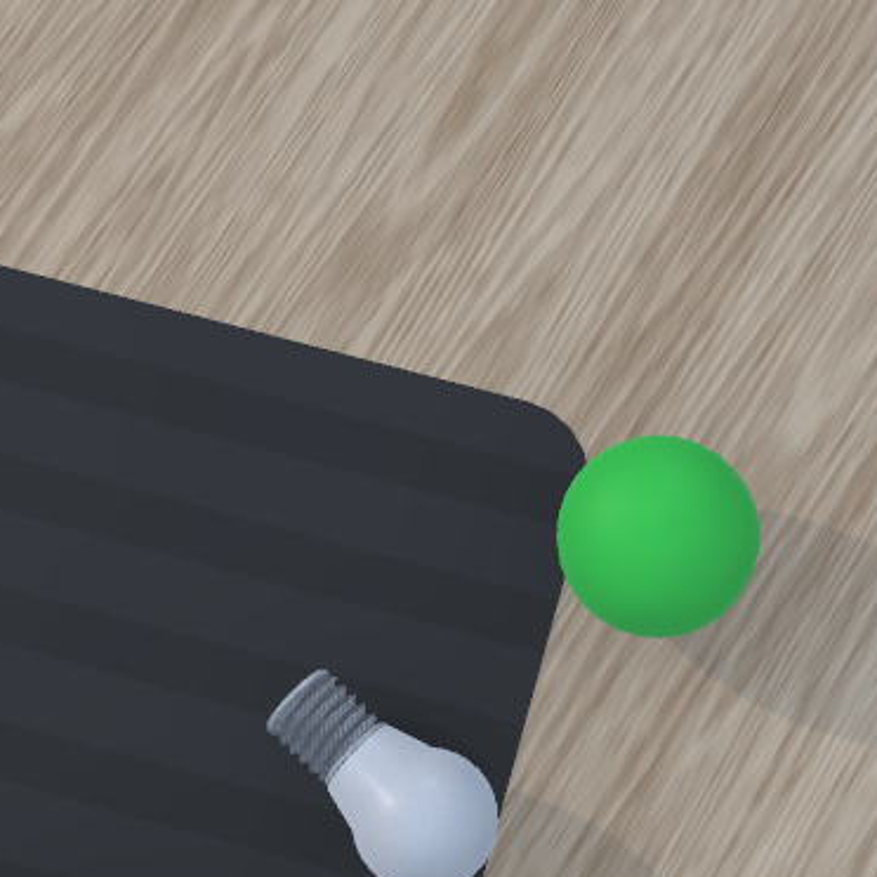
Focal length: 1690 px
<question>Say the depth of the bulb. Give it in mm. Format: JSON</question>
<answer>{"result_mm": 318}</answer>
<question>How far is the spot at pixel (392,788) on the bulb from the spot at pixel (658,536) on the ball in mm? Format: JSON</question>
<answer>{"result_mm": 69}</answer>
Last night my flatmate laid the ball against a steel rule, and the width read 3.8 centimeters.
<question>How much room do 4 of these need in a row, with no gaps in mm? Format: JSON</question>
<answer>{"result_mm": 152}</answer>
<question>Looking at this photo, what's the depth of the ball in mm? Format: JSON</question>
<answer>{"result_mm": 311}</answer>
